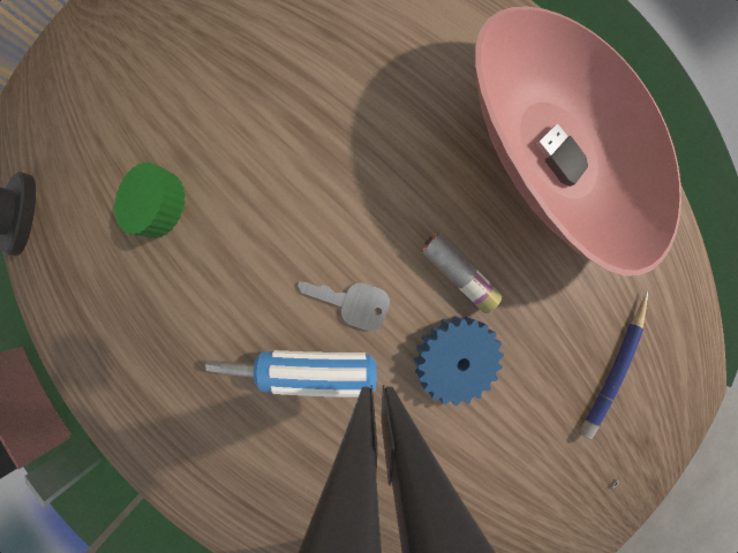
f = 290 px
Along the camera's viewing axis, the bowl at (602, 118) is 5.7 inches out.
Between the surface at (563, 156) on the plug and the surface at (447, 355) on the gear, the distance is 5.7 inches.
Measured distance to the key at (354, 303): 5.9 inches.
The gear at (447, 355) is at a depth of 5.6 inches.
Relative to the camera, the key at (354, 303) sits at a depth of 5.9 inches.
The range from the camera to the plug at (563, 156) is 5.7 inches.
